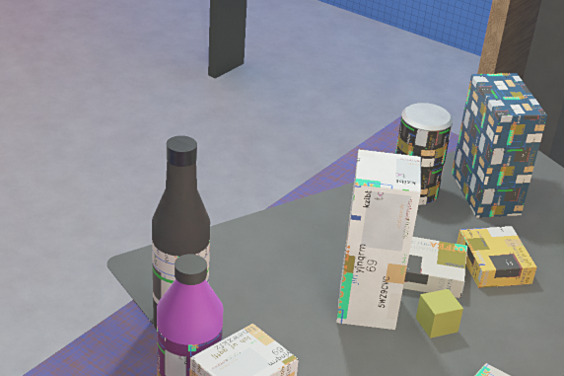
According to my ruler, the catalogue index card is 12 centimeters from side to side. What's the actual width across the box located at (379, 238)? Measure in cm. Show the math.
Depth ≈ 110.2 cm
Edge pixels: (347, 235), (410, 244)
Apparent span = √((410 − 347)² + (244 − 235)²) = 64 px
Focal length ≈ 1040 px
True span = depth × apparent span ÷ focal length = 110.2 × 64 ÷ 1040 = 6.8 cm
